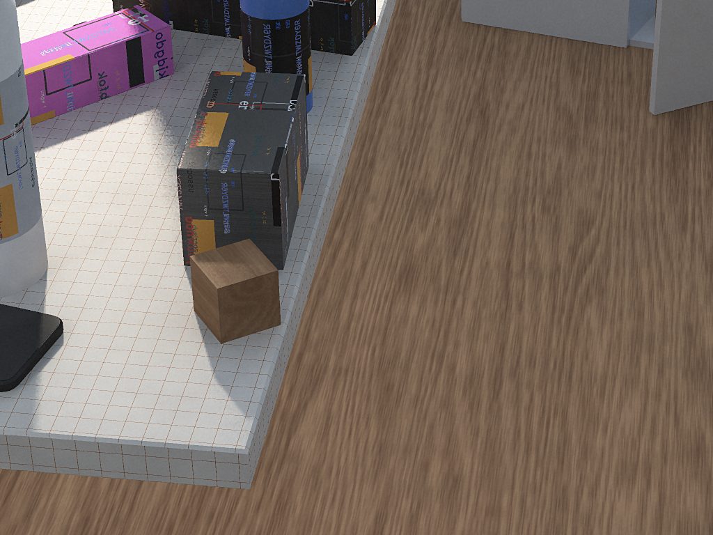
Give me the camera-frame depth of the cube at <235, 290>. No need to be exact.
It's about 1.2 metres away.
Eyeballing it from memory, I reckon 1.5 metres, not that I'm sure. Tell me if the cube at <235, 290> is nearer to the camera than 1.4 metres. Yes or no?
Yes
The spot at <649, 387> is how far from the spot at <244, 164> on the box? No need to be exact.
Close to 1.2 metres.
